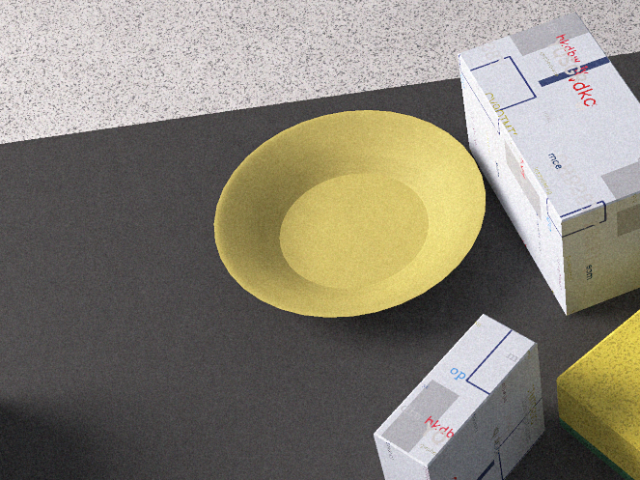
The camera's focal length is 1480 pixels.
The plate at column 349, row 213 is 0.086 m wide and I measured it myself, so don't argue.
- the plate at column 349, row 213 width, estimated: 0.086 m
